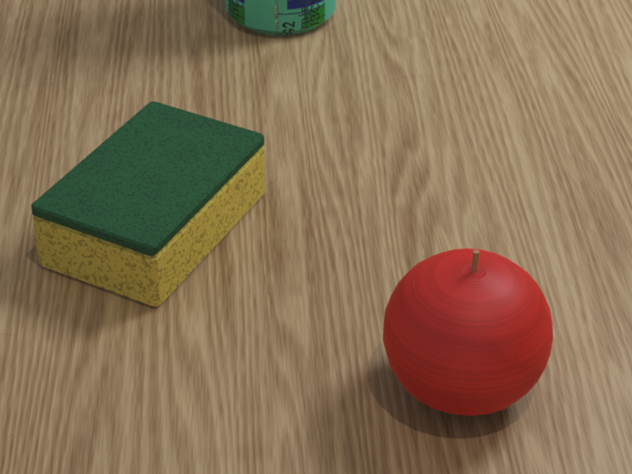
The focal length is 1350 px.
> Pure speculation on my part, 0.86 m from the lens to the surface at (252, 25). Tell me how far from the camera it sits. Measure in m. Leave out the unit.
0.816
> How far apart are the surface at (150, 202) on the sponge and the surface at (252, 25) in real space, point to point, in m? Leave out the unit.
0.226
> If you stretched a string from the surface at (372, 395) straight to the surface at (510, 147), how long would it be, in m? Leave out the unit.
0.208
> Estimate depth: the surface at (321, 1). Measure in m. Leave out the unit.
0.814
